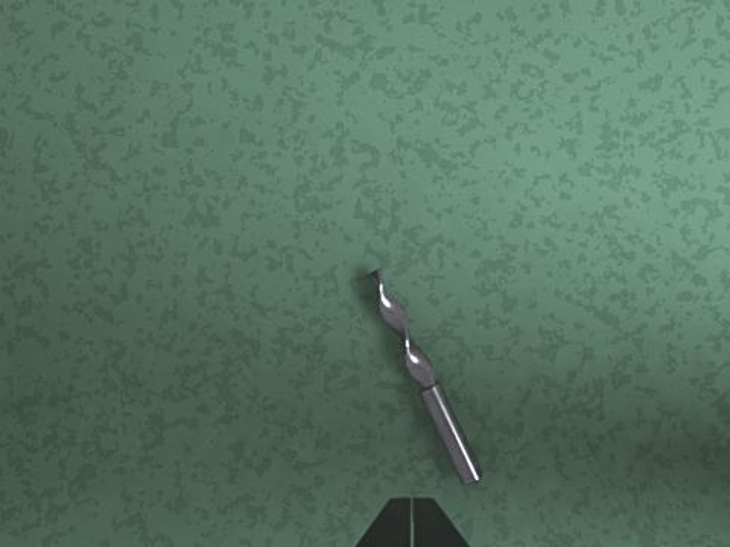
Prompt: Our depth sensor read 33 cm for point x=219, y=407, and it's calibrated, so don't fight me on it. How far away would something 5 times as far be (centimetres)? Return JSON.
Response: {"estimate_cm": 165}

